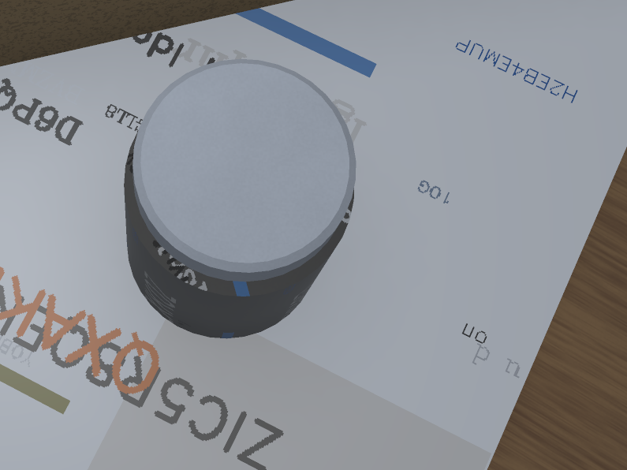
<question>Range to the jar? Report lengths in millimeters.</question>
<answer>The depth is 317 mm.</answer>
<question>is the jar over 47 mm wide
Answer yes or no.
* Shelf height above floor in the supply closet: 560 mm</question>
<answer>Yes.</answer>
